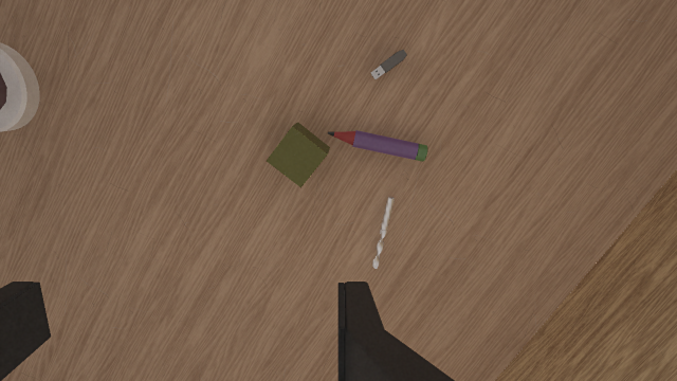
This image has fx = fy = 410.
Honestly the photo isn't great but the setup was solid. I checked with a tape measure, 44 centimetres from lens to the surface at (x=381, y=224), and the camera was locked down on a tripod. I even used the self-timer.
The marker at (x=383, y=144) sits 40 centimetres from the camera.
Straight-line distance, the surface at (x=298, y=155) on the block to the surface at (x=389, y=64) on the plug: 12 centimetres.
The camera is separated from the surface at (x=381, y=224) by 44 centimetres.
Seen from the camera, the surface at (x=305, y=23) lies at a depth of 39 centimetres.
